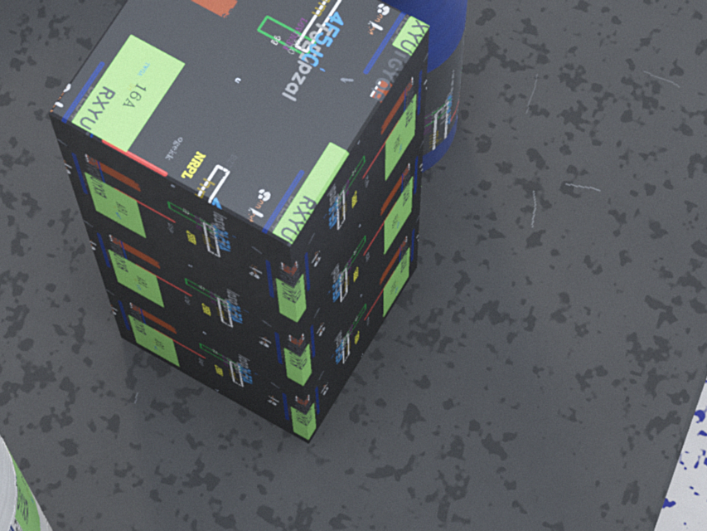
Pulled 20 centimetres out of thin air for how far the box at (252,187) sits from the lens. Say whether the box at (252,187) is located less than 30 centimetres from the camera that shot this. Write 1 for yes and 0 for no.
0
